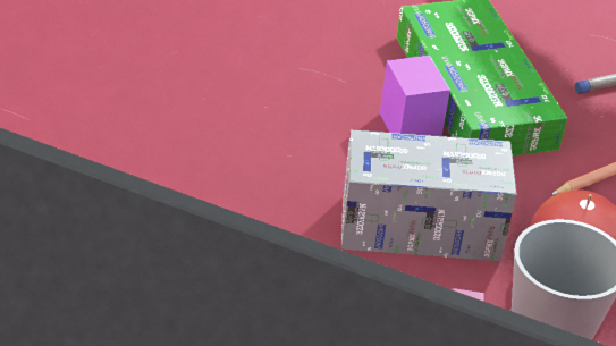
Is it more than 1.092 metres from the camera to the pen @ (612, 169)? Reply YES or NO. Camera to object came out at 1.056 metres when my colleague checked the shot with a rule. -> NO
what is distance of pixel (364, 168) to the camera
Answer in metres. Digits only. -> 0.945
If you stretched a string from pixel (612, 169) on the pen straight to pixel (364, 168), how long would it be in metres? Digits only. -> 0.229
